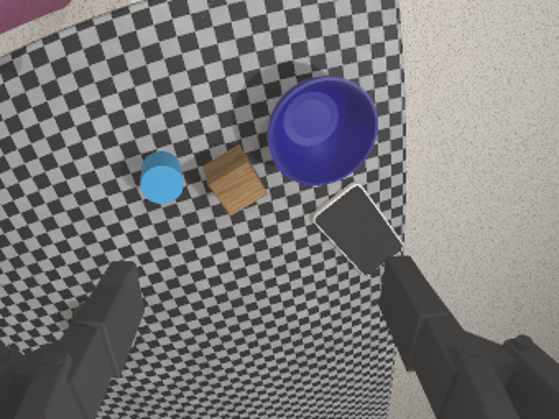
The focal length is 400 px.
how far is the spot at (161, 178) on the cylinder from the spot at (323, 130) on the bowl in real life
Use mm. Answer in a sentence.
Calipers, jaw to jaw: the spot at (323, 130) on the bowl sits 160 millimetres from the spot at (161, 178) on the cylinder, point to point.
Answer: From the spot at (323, 130) on the bowl to the spot at (161, 178) on the cylinder it is 160 millimetres.
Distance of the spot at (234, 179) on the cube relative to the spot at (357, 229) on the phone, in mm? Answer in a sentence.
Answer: The straight-line distance between the spot at (357, 229) on the phone and the spot at (234, 179) on the cube is 182 millimetres.
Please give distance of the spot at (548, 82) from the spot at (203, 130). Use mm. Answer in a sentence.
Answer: The segment joining the spot at (548, 82) and the spot at (203, 130) has a length of 1672 millimetres.
